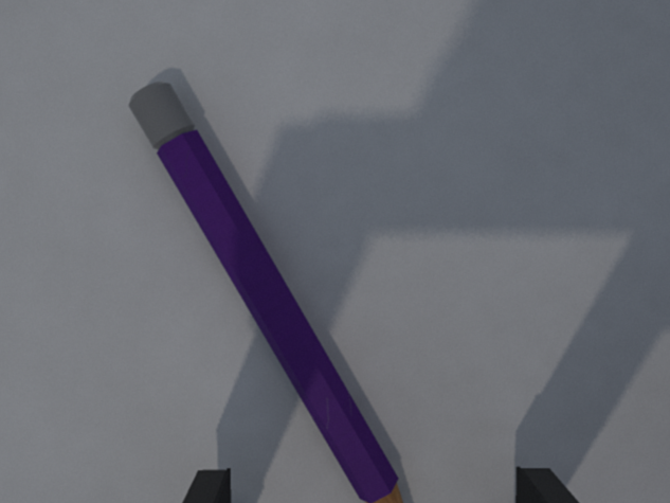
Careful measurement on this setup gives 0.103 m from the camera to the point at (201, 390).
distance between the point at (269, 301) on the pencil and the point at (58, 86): 0.049 m
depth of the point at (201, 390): 0.103 m
